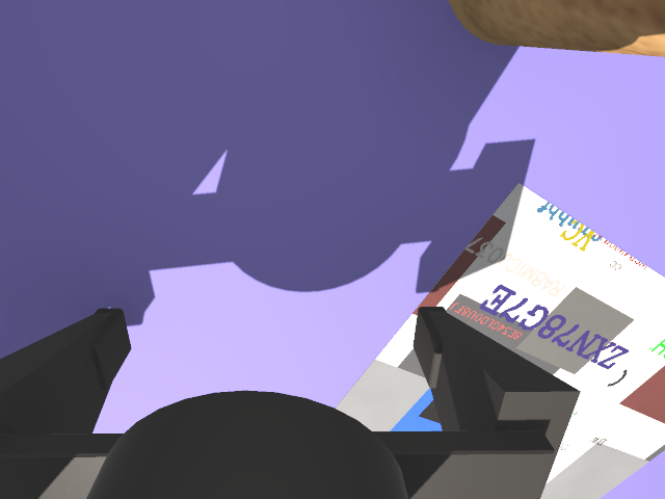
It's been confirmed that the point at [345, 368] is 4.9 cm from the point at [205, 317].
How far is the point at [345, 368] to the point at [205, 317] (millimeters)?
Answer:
49 millimetres
